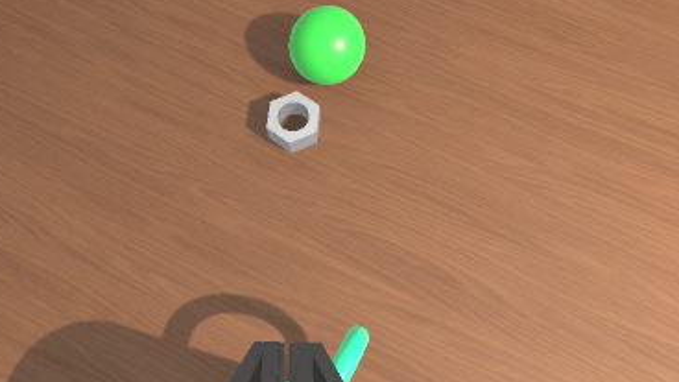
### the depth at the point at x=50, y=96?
14.3 inches

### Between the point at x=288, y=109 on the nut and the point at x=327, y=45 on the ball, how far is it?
2 inches

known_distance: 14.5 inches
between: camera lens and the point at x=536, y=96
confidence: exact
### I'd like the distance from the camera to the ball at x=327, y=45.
12.9 inches

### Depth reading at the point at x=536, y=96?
14.5 inches

